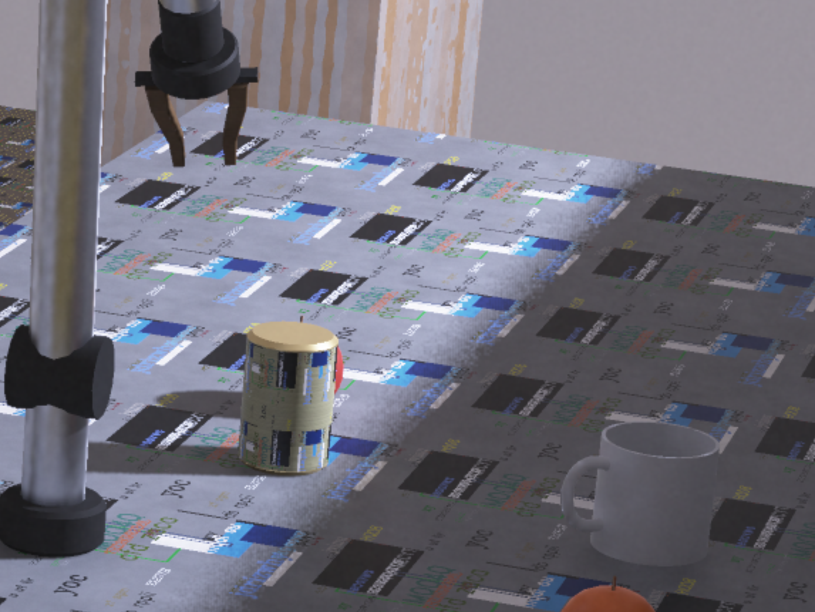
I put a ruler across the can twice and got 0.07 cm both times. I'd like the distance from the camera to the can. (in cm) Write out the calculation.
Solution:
0.07 cm can't be right, so I'll go by the picture.
Actual size: about 7.3 cm
Edges: (242, 395), (333, 402)
Apparent size = sqrt((333 - 242)^2 + (402 - 395)^2) = 91 px
Focal length: about 3800 px
Distance = focal length * actual size / apparent size = 3800 * 7.3 / 91 = 304.8 cm
